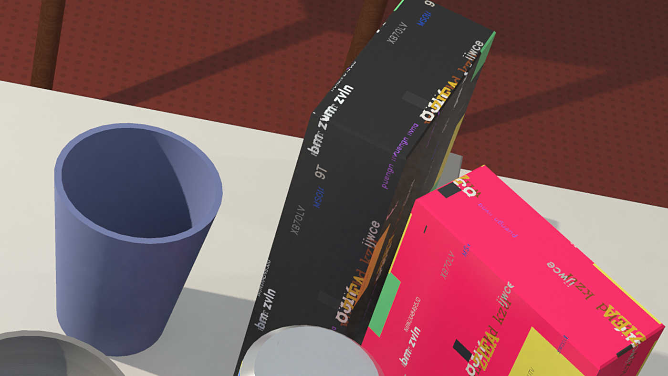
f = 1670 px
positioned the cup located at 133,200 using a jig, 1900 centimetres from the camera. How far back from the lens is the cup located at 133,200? I think there's been a mix-up: it looks like 74.3 centimetres, not 1900 centimetres.
